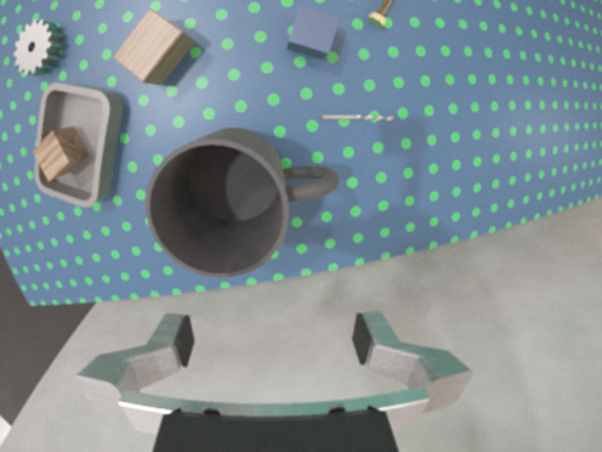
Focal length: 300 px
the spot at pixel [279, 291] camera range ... 439mm
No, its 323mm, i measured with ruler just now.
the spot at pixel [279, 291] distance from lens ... 323mm
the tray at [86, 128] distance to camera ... 154mm
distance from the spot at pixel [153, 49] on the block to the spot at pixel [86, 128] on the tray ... 80mm
